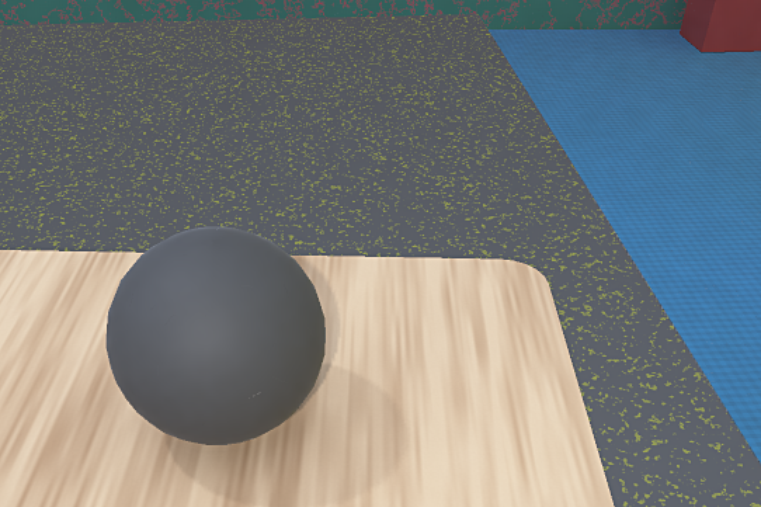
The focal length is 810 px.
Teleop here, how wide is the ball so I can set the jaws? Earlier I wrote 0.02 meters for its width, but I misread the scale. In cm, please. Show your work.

Distance ≈ 19.9 cm
Edge pixels: (107, 335), (325, 335)
Size in the image = 325 − 107 = 218 px
Actual size = distance × size in the image / focal length = 19.9 × 218 / 810 = 5.4 cm
